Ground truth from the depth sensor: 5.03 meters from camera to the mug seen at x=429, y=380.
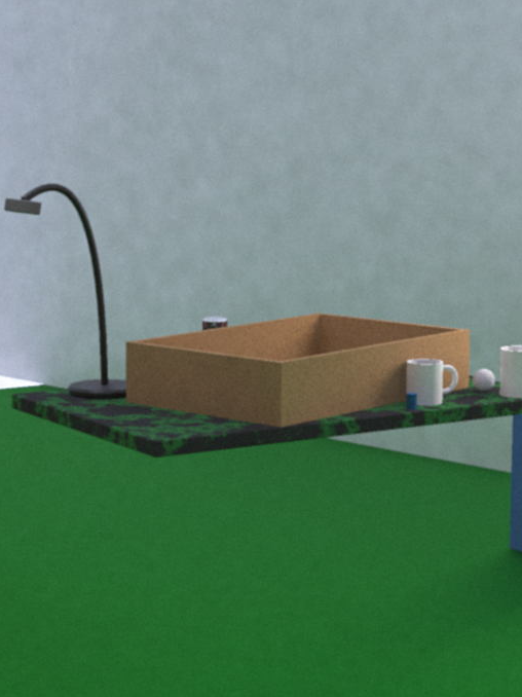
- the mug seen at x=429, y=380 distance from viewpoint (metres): 5.03
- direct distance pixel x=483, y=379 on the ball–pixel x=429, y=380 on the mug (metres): 0.25
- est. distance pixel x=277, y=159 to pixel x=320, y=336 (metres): 4.27
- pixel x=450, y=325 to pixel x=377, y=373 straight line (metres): 4.15
